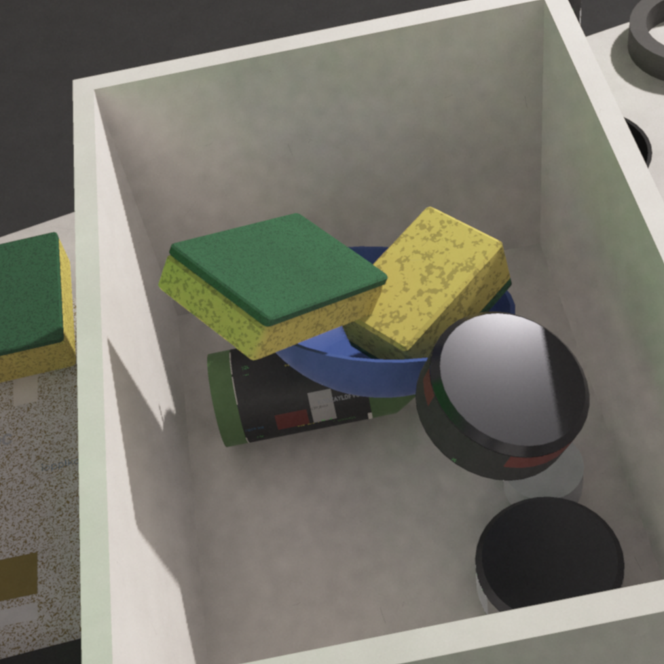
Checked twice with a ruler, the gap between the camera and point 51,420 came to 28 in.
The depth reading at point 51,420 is 28 in.
